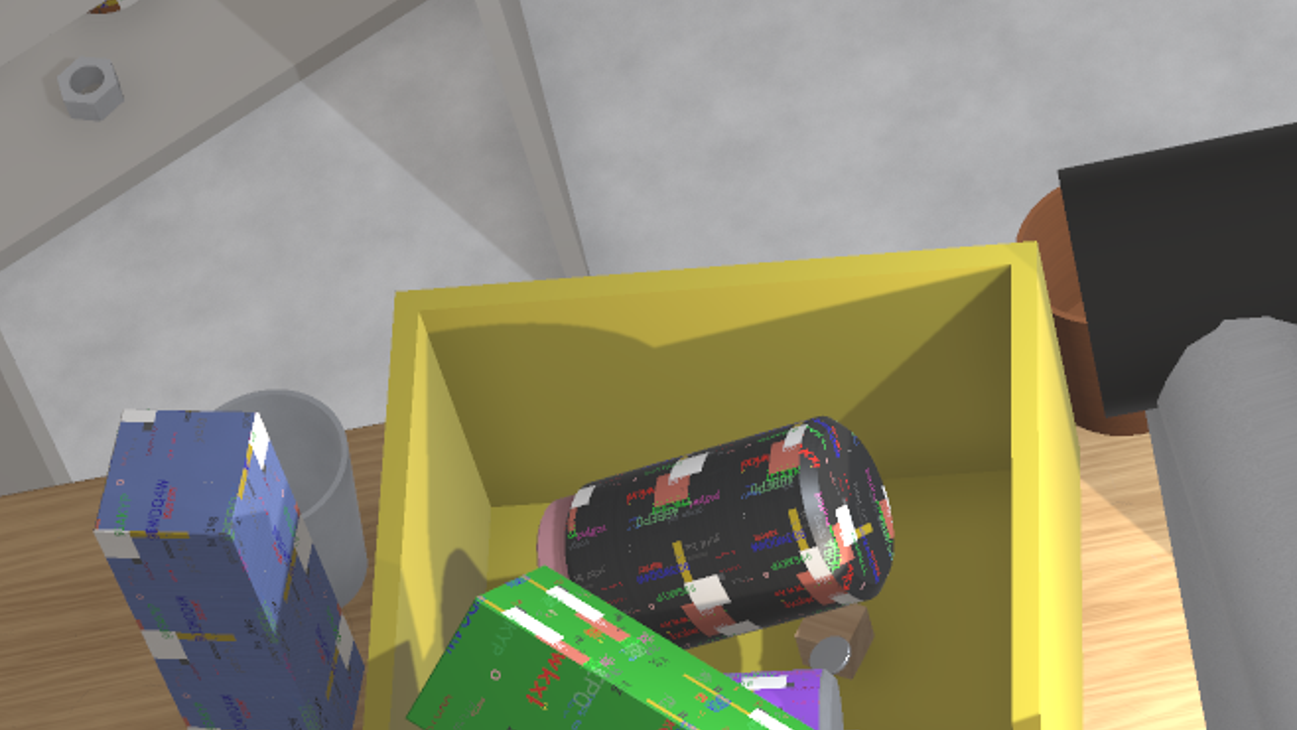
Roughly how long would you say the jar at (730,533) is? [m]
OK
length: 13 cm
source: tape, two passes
0.13 m
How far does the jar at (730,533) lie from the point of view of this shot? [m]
approximately 2.23 m
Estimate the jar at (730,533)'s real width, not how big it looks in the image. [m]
approximately 0.08 m
